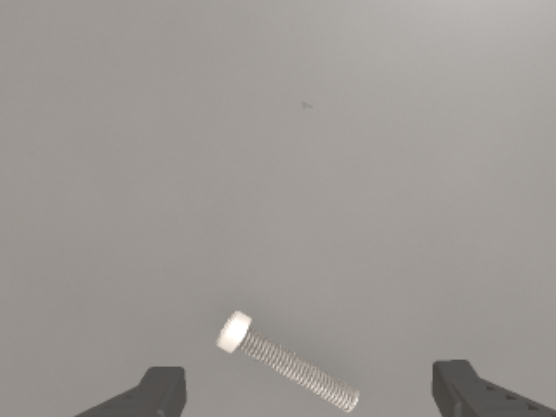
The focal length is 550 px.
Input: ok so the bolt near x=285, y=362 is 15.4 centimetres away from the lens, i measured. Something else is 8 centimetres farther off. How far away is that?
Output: 23.4 centimetres.
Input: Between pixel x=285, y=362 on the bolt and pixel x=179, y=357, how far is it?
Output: Around 3.3 centimetres.
